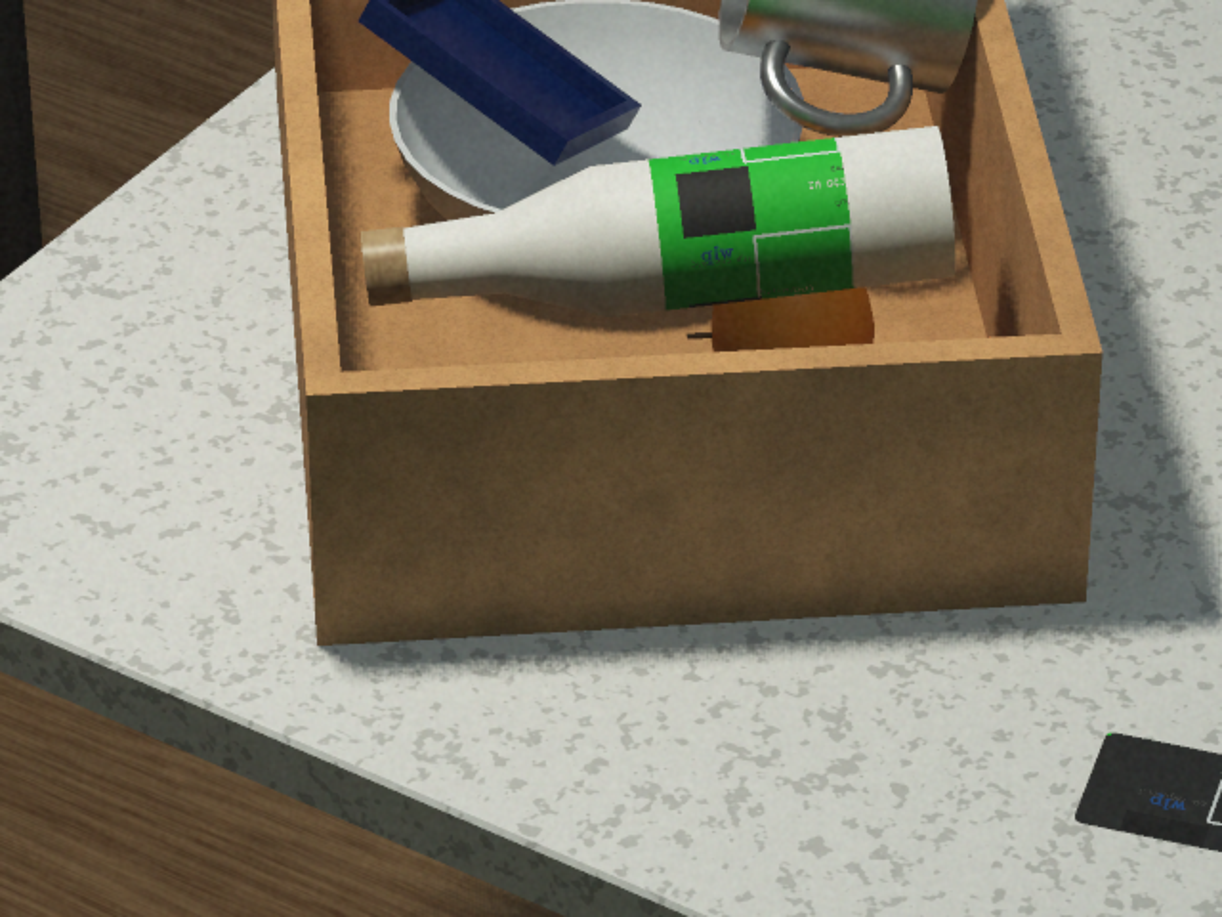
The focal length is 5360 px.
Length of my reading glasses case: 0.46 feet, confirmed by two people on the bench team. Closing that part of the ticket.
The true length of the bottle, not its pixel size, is 0.8 feet.
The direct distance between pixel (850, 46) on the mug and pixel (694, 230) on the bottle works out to 0.5 feet.
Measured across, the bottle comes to 0.2 feet.
